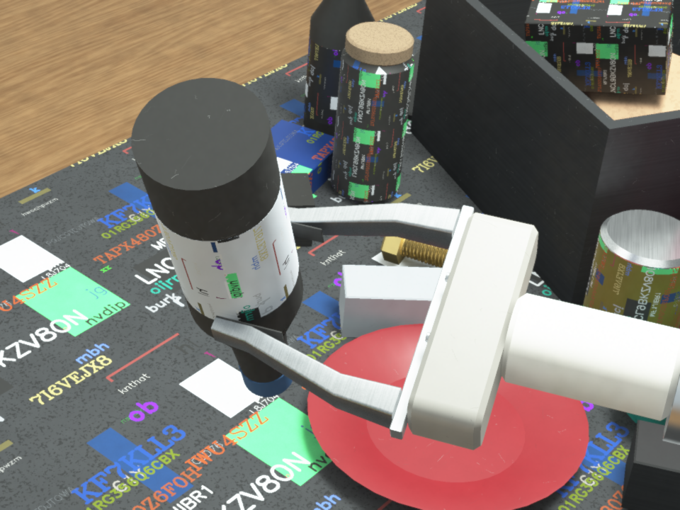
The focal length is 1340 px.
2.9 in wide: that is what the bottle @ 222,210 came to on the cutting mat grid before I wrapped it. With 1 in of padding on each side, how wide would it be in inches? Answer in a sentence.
That would be 4.9 in.
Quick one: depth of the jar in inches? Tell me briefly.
57 in from the camera.
